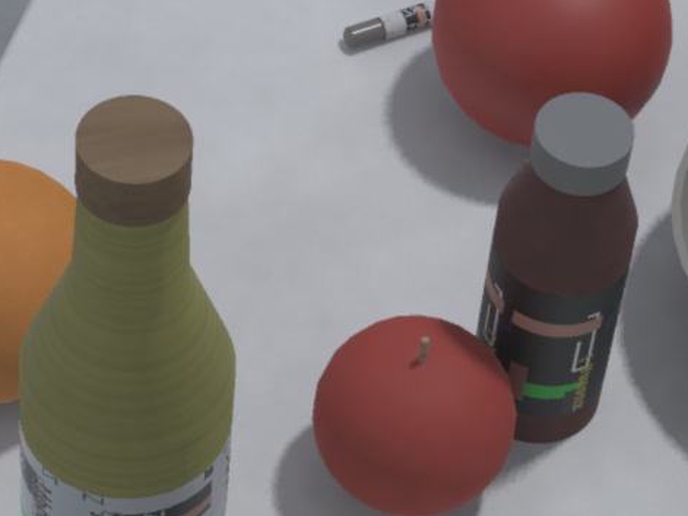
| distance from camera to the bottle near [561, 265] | 955 millimetres |
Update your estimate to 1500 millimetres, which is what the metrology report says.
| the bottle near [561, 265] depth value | 1500 millimetres |
